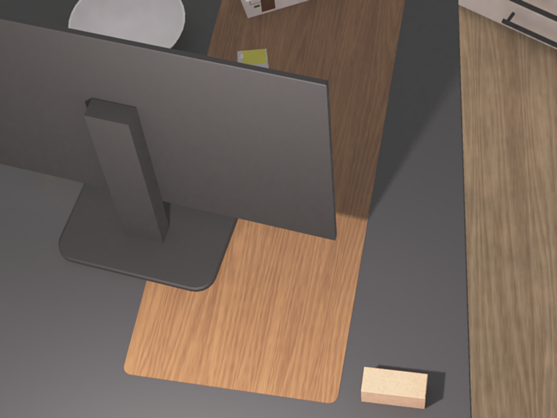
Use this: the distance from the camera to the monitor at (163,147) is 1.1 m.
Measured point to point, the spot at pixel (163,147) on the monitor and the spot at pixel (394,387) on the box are 0.3 m apart.
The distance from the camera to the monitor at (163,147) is 1.1 m.
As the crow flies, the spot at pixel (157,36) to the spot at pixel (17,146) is 0.25 m.
